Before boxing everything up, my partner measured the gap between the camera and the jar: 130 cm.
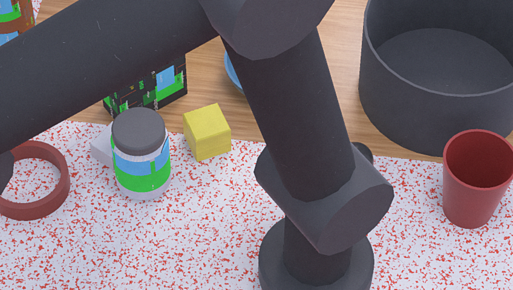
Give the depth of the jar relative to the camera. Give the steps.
Depth ≈ 130.0 cm (as stated)
No estimate is needed, so the answer is 130.0 cm.
